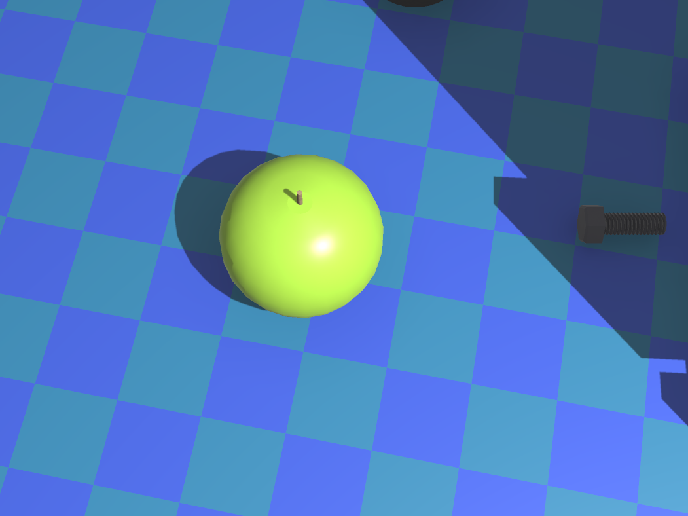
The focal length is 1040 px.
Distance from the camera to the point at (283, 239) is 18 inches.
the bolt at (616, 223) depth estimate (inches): 20.6
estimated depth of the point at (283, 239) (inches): 18
